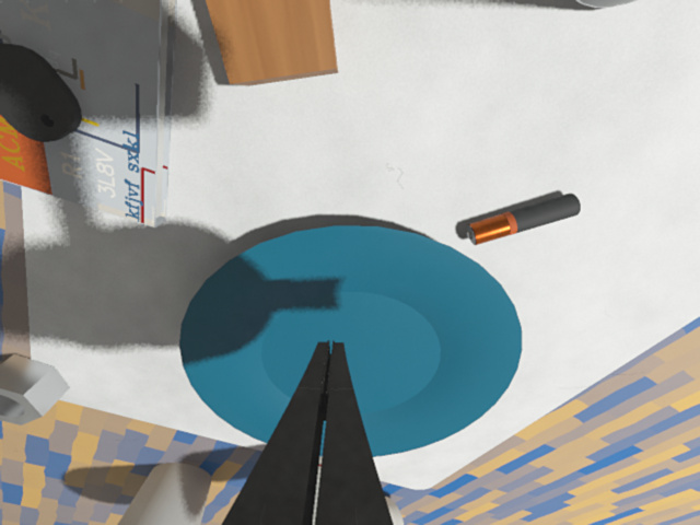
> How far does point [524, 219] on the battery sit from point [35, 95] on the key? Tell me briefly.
Just about 18.7 cm.
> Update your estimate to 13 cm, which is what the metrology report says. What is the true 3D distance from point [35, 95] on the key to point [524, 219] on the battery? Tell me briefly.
The answer is 13 cm.
